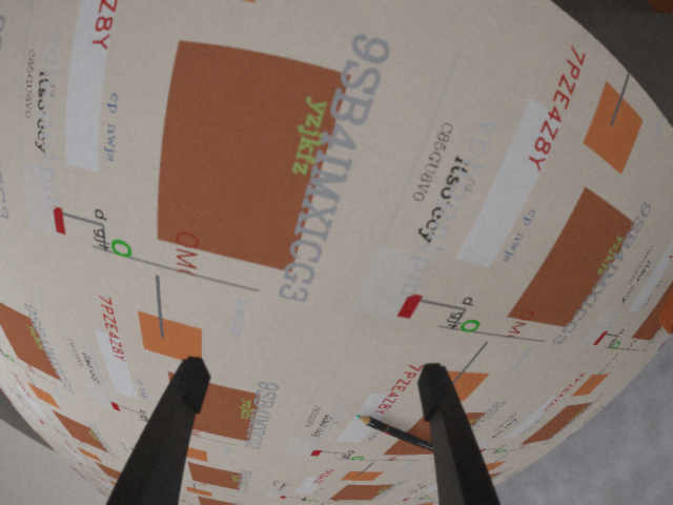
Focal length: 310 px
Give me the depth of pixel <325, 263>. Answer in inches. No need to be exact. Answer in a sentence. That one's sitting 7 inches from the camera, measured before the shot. Pixel <325, 263> sits 7 inches from the camera.
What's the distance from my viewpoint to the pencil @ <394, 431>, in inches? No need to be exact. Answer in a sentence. Measured from the camera, the pencil @ <394, 431> is 11 inches away.
